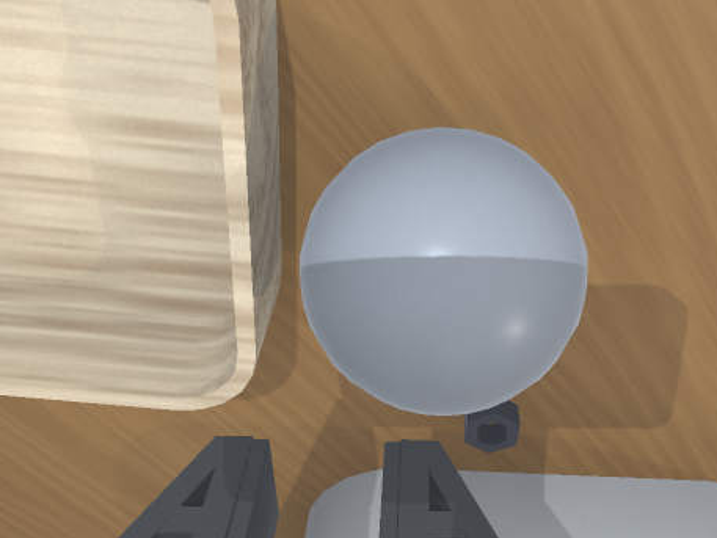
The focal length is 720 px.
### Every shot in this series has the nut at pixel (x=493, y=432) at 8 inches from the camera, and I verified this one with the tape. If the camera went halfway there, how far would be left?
4 inches

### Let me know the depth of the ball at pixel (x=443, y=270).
4.5 inches

